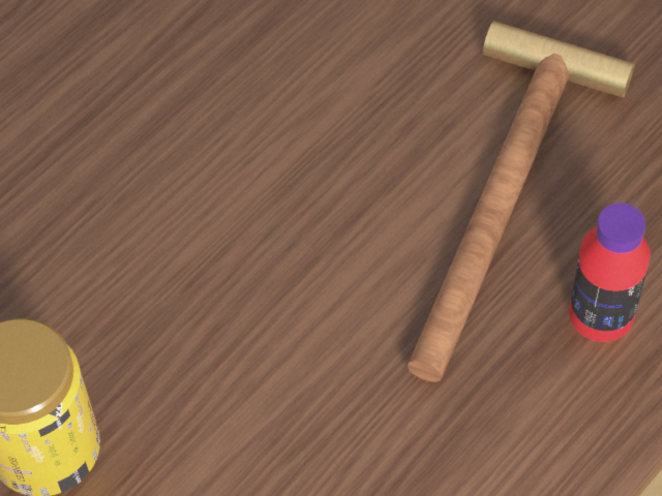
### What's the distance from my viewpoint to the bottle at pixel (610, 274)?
115.8 cm

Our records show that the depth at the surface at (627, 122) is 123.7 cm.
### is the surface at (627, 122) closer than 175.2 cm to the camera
yes

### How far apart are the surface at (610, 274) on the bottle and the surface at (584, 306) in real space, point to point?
4.8 cm

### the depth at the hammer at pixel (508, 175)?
118.8 cm

